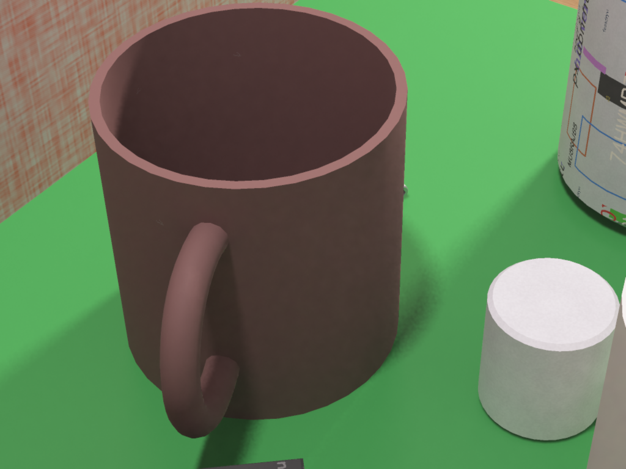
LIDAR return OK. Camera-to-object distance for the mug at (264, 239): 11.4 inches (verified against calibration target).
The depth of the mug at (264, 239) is 11.4 inches.
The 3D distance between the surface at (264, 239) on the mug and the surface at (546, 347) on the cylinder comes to 2.8 inches.
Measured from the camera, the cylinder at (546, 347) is 11.9 inches away.
